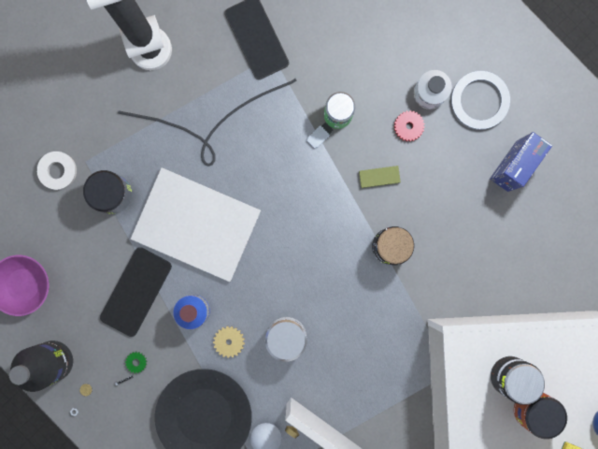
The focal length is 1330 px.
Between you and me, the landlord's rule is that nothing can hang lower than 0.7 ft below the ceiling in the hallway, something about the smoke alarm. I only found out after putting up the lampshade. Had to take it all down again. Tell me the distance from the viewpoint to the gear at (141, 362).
It's about 8 ft away.
